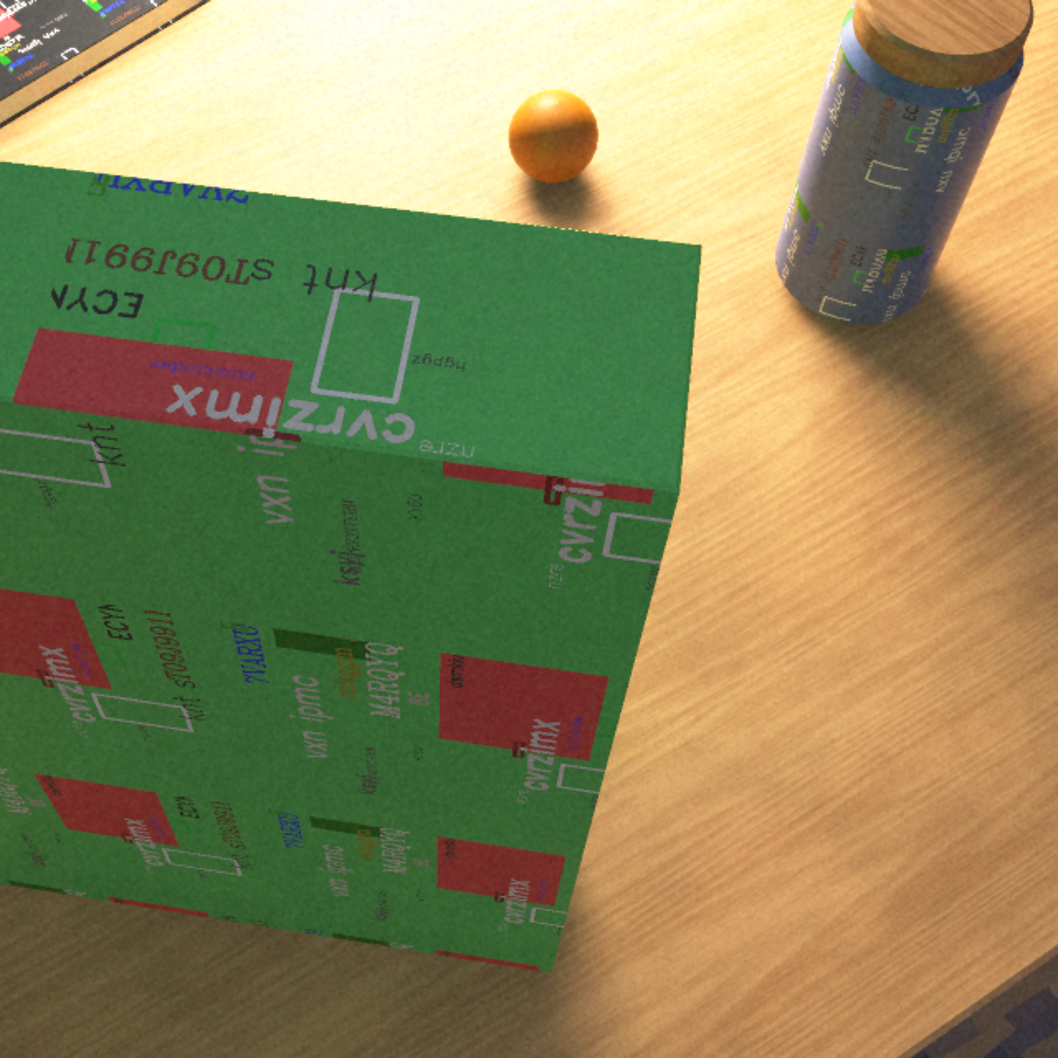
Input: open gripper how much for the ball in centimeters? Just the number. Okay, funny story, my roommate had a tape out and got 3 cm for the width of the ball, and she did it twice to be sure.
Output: 3
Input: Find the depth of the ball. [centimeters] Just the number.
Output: 50.3
